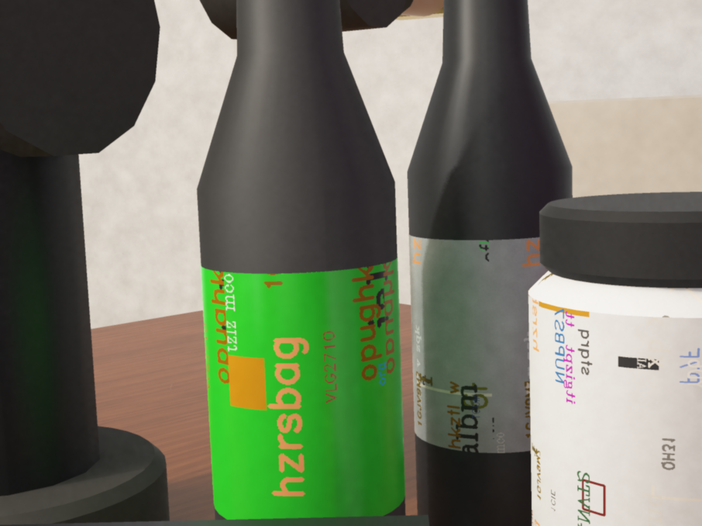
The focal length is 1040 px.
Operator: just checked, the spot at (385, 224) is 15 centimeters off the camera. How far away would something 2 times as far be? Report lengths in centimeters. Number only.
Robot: 30
